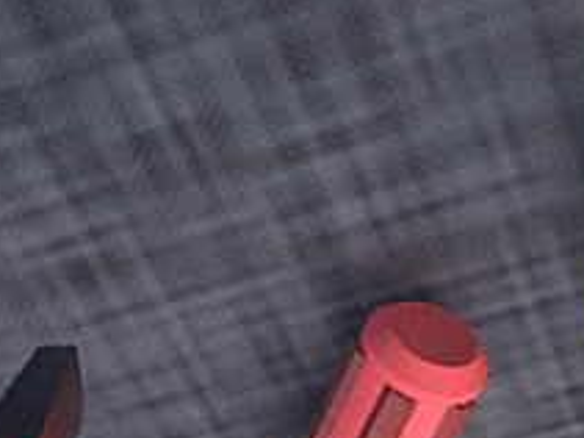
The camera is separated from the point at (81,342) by 22.7 cm.
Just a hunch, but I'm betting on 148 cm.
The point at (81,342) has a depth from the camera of 22.7 cm.
